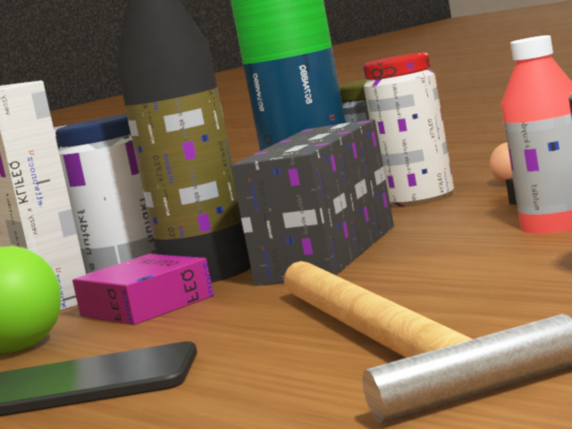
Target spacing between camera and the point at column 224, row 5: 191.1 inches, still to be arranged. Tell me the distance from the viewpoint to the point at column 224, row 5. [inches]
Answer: 169.6 inches.
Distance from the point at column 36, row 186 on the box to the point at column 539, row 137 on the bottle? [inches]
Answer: 15.4 inches.
